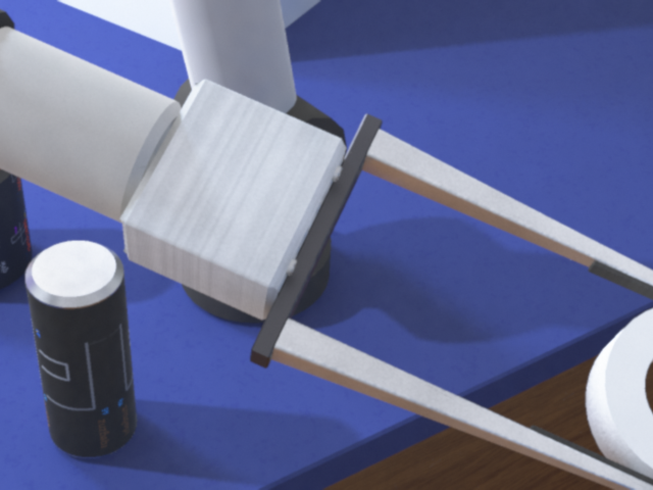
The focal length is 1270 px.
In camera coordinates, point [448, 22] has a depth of 115 cm.
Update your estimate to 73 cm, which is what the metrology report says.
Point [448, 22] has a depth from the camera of 73 cm.
